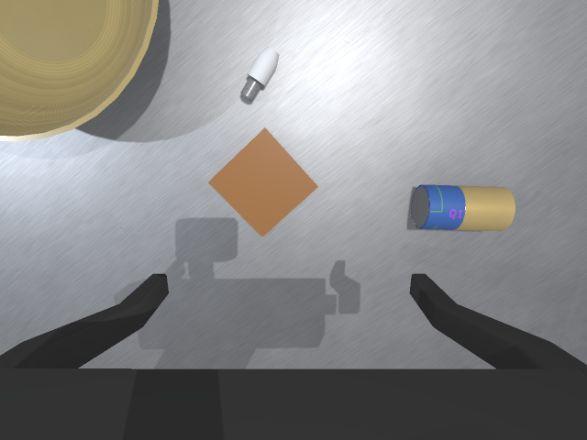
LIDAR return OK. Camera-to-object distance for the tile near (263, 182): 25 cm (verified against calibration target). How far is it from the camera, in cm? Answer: 25
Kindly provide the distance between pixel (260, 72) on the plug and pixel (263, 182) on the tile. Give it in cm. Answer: 7.6
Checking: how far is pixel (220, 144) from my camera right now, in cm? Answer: 24.4
